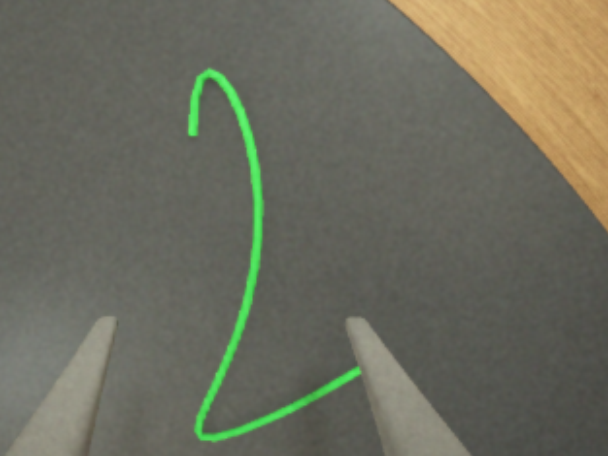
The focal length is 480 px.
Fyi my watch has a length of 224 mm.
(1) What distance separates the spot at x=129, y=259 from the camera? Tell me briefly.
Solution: Close to 247 mm.
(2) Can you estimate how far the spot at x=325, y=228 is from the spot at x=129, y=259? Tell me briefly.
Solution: I'd say 106 mm.
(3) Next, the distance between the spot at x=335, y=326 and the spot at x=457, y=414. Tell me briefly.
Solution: Roughly 86 mm.
